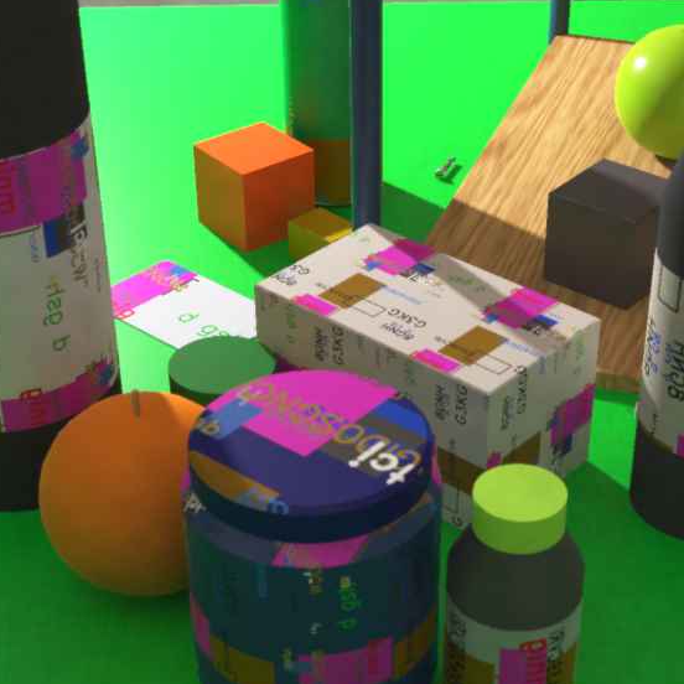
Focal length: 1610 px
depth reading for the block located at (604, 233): 75.7 centimeters.
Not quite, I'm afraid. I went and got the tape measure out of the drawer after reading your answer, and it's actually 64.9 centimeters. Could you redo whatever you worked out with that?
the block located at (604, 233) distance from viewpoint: 64.9 centimeters.
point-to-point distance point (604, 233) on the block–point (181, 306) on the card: 17.7 centimeters.
